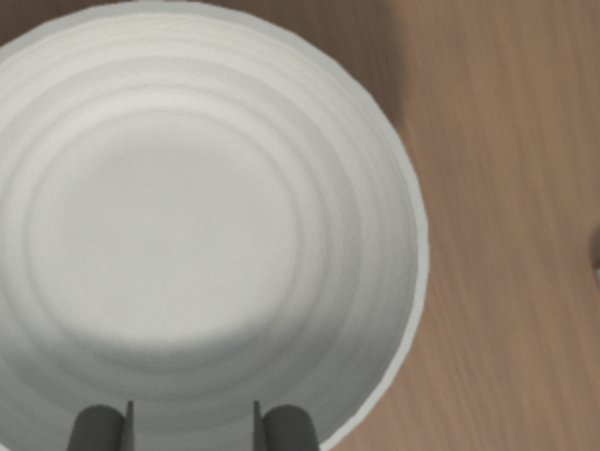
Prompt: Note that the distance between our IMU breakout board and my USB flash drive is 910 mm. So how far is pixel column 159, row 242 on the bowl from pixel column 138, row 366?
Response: roughly 43 mm

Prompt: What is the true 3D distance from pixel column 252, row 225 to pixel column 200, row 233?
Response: roughly 17 mm

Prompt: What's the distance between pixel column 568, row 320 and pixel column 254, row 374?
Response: roughly 107 mm

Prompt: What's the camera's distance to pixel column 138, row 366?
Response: roughly 241 mm

